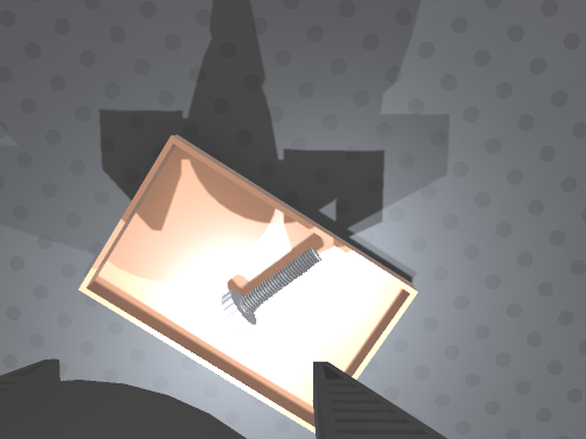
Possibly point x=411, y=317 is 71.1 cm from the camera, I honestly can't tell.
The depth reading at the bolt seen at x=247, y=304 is 22.1 cm.
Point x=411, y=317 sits 23.8 cm from the camera.
